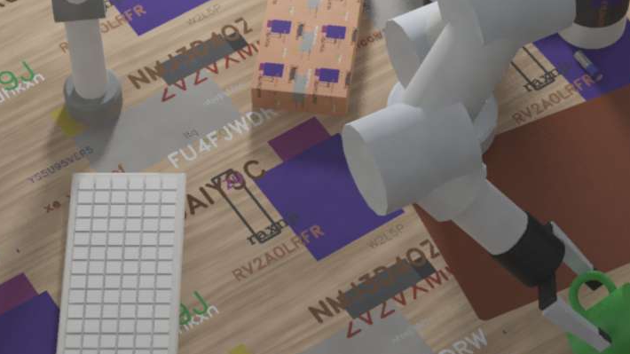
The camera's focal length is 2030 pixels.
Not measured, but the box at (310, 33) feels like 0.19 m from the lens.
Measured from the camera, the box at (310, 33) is 2.43 m away.
